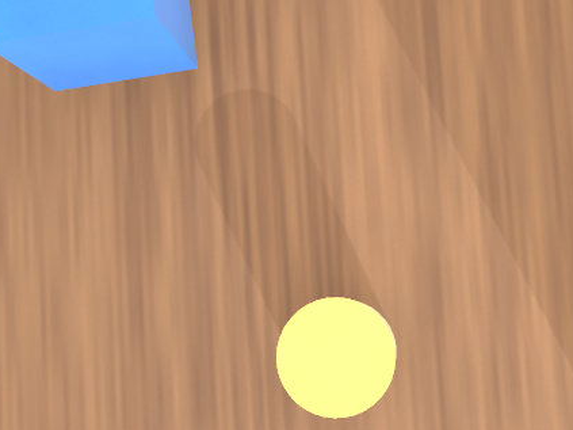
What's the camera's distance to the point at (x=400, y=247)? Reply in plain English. The camera is 23.5 cm from the point at (x=400, y=247).
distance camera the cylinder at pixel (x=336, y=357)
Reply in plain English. That's 20.1 cm.
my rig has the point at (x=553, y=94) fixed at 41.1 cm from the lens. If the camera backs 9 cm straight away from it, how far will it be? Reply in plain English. It works out to 50.1 cm.
